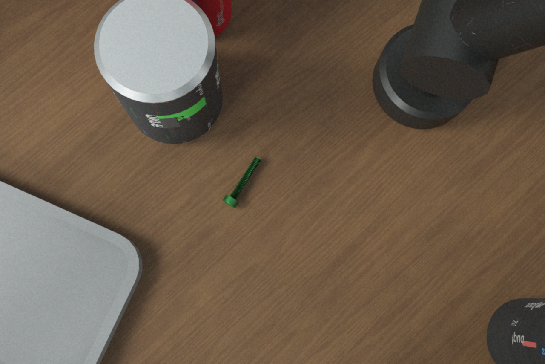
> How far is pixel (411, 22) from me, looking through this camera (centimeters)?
49.7
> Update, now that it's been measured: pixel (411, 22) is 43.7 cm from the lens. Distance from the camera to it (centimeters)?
43.7
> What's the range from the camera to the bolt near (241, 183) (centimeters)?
40.4
